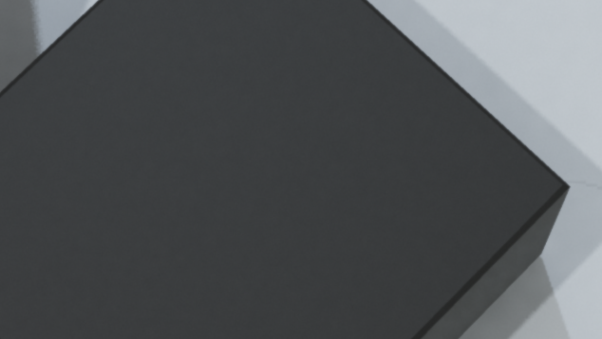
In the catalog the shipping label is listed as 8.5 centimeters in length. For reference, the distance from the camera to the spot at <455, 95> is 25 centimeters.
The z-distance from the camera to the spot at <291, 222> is 24.6 centimeters.
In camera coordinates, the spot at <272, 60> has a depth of 25.1 centimeters.
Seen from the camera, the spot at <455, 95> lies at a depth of 25 centimeters.
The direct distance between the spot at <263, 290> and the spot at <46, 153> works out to 2.5 centimeters.
